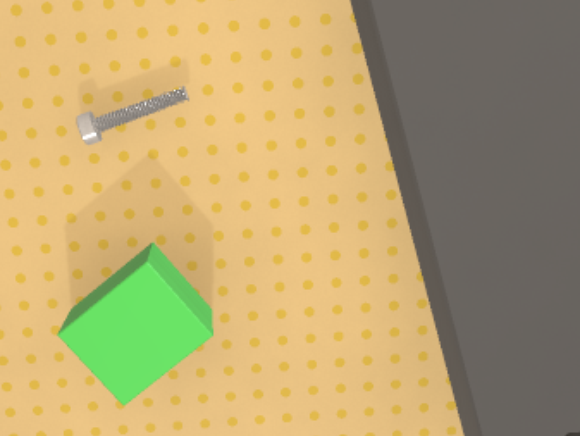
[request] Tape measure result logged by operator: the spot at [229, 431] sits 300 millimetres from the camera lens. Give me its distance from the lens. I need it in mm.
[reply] 300 millimetres
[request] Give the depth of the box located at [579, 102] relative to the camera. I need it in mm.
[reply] about 255 millimetres
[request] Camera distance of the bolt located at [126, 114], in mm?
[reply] about 257 millimetres
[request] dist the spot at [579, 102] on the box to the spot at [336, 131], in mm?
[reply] about 85 millimetres
